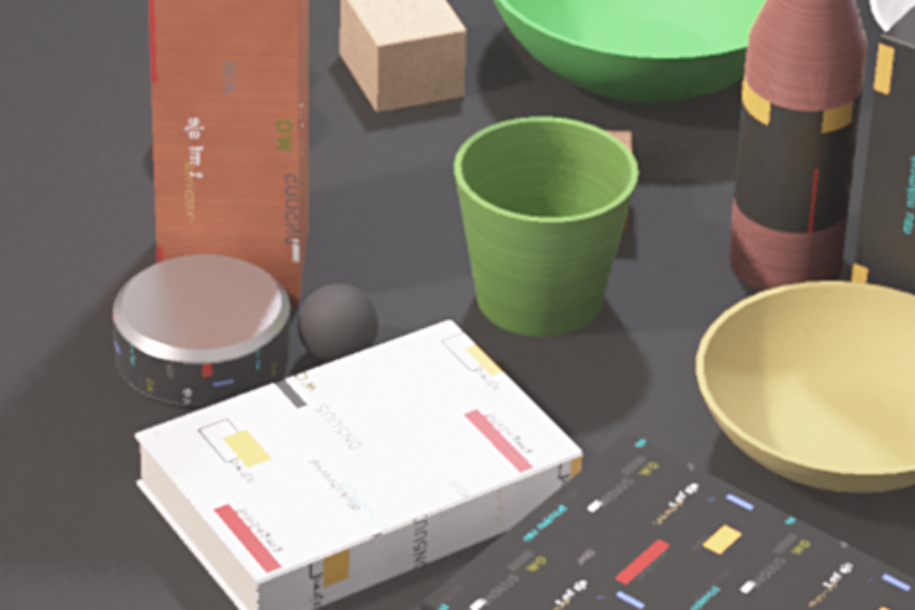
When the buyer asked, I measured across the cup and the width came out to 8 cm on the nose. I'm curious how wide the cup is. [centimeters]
8 cm
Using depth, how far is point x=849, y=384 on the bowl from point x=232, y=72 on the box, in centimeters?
Roughly 35 cm
